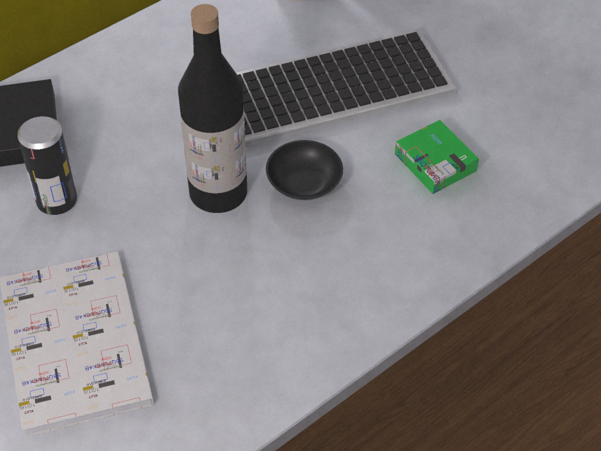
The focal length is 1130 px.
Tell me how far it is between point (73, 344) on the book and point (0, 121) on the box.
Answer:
37 cm
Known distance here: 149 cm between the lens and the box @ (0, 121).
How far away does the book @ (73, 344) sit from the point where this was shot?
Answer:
129 cm
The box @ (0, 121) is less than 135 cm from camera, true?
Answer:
No
